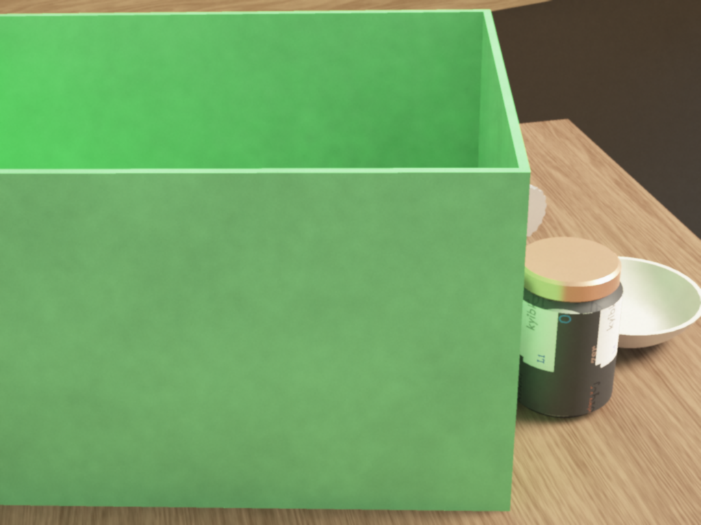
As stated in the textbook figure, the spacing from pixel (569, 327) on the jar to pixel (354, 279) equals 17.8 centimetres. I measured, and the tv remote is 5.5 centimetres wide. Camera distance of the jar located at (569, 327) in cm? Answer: ~69.9 cm
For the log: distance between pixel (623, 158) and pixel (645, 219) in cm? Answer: ~239.8 cm
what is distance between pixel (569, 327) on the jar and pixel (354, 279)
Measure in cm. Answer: 17.8 cm
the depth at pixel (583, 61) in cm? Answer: ~413 cm
